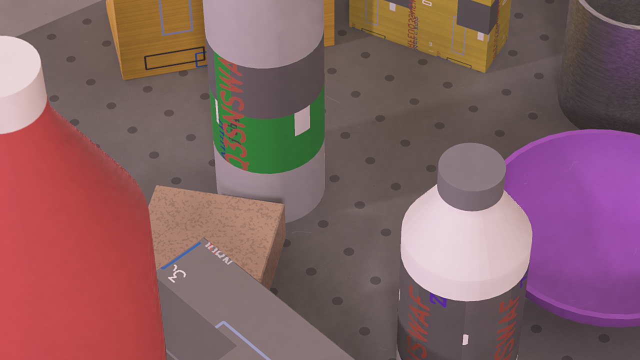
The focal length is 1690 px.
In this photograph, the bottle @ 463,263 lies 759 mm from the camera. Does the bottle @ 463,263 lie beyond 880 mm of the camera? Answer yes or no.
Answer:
no
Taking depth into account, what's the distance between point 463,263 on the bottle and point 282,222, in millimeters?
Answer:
160 mm
